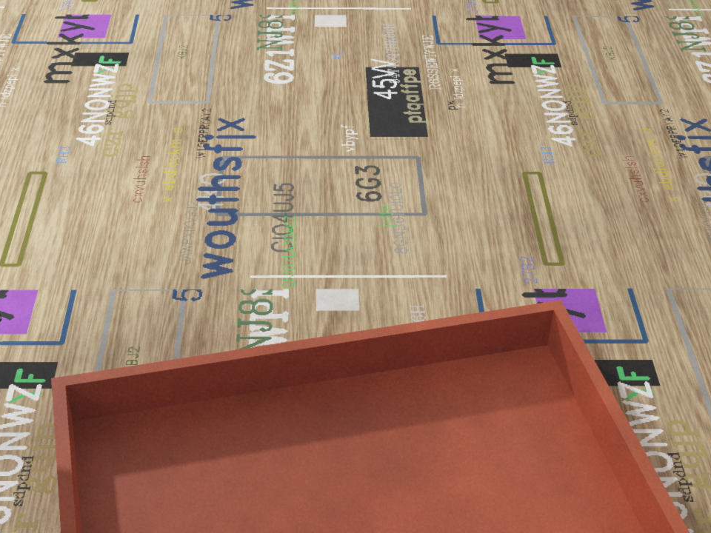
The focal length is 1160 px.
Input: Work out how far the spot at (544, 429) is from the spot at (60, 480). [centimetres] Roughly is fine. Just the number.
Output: 28
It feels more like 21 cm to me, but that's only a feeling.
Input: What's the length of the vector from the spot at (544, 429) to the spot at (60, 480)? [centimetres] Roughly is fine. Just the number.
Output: 28
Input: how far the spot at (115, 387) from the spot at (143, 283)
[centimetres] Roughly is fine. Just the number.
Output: 12
